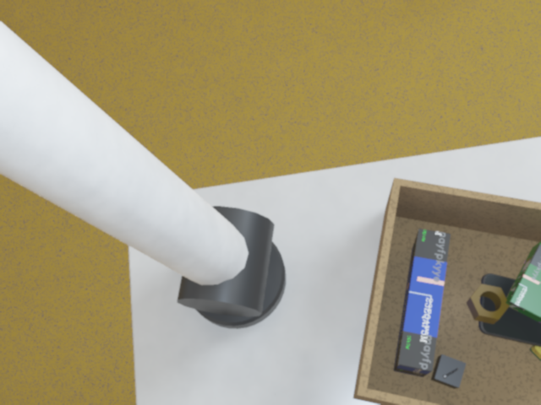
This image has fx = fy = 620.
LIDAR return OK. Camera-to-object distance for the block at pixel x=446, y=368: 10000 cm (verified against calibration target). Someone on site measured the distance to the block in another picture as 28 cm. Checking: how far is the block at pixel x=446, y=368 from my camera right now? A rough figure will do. That 10000 cm doesn't fit this picture. I'd estimate 76 cm.
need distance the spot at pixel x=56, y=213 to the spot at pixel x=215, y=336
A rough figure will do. 104 cm
